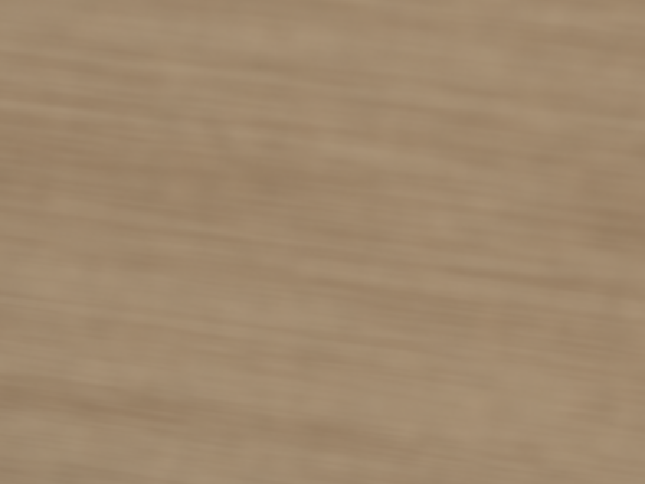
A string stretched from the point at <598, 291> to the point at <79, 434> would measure 10.4 centimeters.
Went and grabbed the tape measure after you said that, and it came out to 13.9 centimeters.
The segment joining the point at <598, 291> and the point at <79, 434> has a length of 13.9 centimeters.
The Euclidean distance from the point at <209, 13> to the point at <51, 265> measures 8.3 centimeters.
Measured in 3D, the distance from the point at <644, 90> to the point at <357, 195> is 6.4 centimeters.
